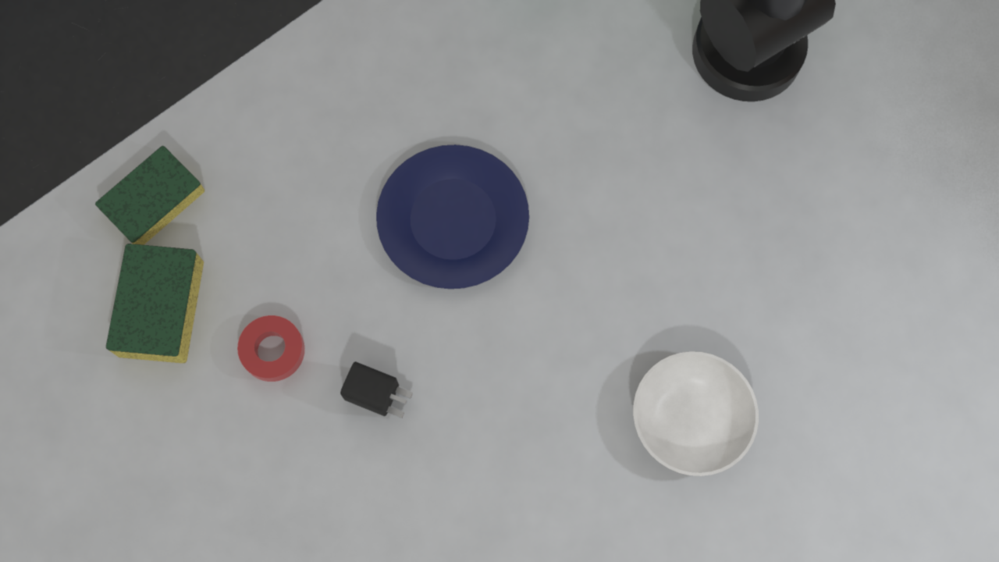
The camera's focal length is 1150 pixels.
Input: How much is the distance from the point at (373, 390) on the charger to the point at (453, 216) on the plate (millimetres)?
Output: 217
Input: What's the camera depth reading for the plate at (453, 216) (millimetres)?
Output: 1243
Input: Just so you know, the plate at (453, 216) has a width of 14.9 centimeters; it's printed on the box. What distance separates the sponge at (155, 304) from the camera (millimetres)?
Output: 1072
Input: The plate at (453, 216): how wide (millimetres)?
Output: 149
